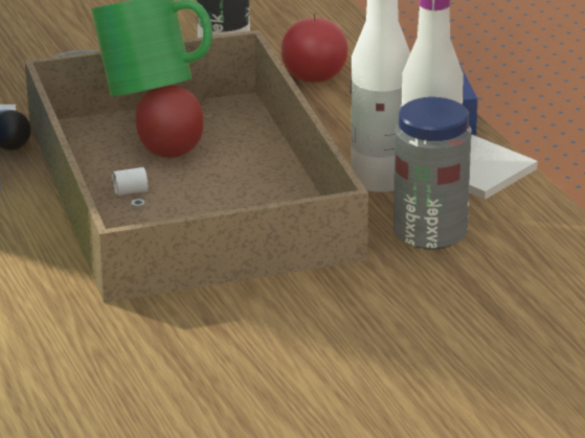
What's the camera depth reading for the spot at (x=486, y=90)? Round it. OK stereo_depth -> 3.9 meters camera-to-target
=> 3.9 meters
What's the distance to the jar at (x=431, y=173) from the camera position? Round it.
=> 2 meters
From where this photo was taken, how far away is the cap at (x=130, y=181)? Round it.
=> 2.2 meters
